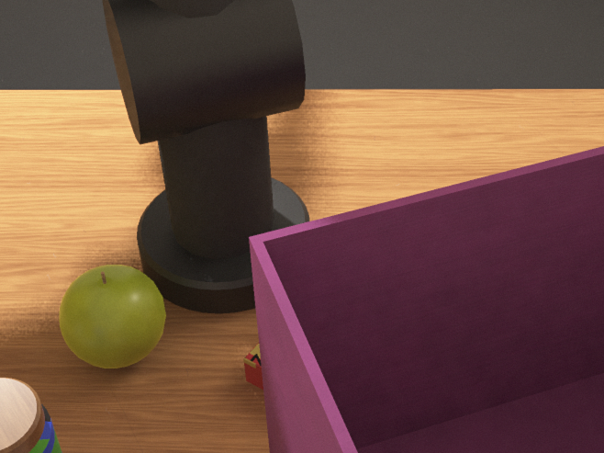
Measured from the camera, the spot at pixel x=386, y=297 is 62 cm away.
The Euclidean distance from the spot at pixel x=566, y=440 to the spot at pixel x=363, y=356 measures 17.1 cm.
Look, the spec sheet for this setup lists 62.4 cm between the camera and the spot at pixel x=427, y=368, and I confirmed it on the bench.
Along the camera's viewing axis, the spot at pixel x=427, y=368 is 62.4 cm out.
